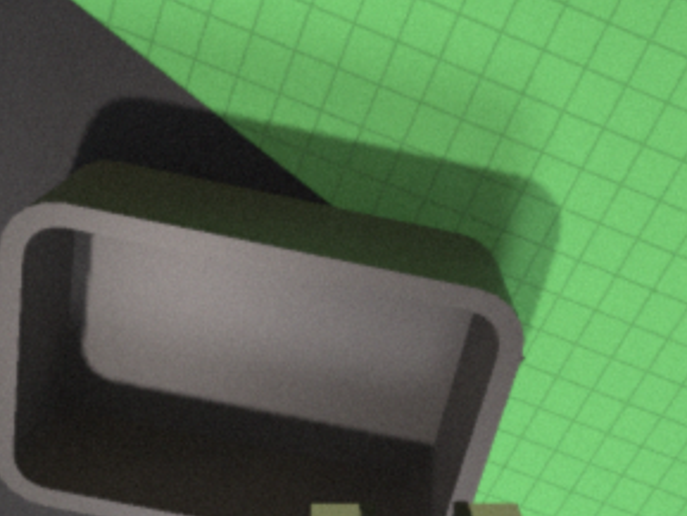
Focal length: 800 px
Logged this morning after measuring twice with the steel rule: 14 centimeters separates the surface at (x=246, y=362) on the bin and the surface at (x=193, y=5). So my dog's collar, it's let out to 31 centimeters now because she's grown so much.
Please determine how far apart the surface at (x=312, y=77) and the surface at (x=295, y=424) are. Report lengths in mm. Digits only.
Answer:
145
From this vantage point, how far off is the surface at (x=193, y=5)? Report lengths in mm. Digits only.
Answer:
286
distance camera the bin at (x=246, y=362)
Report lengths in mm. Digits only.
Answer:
330
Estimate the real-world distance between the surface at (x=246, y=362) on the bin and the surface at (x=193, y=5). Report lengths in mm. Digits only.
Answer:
140
